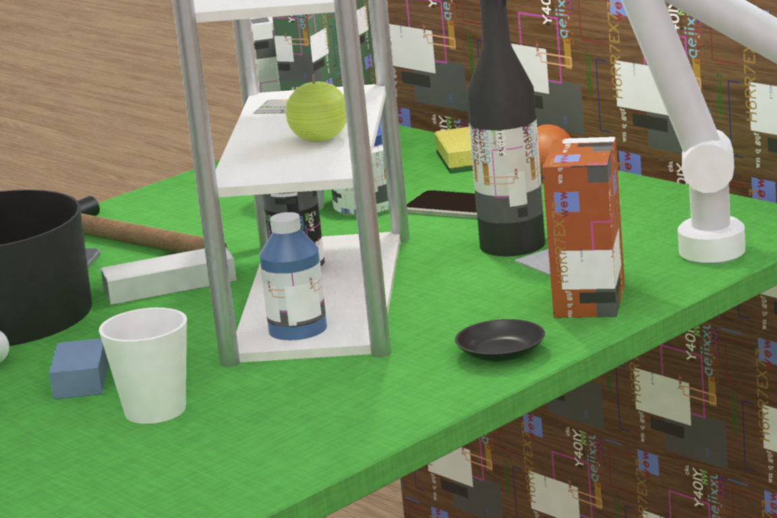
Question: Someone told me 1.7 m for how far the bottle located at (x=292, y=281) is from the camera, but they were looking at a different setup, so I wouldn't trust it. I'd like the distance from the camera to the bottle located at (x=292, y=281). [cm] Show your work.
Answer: Actual size ~ 13.3 cm
Endpoints: (283, 212), (299, 339)
Size in the image = sqrt((299 - 283)**2 + (339 - 212)**2) = 128 px
Focal length ~ 2140 px
Distance = focal length * actual size / size in the image = 2140 * 13.3 / 128 = 222.4 cm
